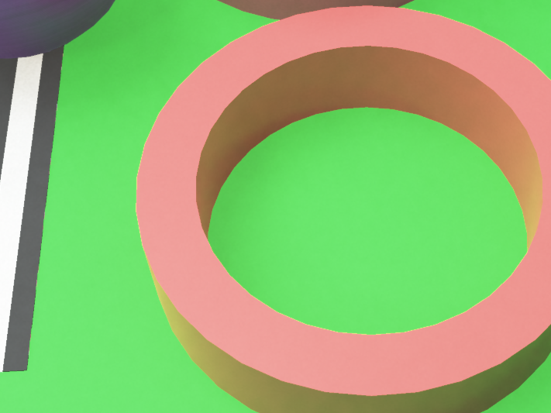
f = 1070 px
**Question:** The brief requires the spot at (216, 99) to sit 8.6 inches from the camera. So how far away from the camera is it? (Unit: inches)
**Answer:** 9.8 inches

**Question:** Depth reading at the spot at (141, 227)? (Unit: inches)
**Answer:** 9.1 inches

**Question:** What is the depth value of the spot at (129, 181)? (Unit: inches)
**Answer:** 10.5 inches

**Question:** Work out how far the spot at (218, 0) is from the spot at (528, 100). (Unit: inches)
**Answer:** 3.8 inches

